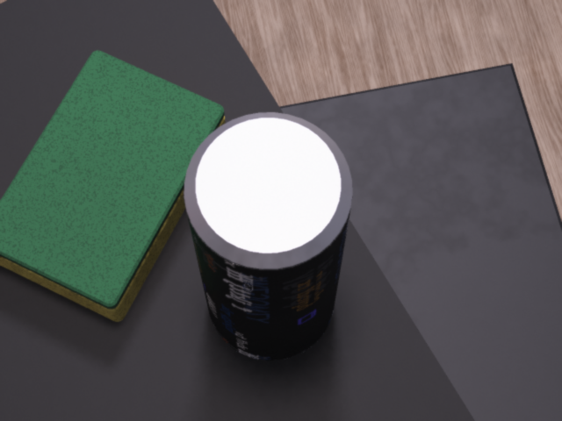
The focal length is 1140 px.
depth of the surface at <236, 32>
The z-distance from the camera to the surface at <236, 32> is 138.1 centimeters.
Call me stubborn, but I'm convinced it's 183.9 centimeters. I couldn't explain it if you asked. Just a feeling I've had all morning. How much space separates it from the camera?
The z-distance from the camera to the surface at <236, 32> is 138.1 centimeters.
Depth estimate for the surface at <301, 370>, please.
The distance between the lens and the surface at <301, 370> is 46.9 centimeters.
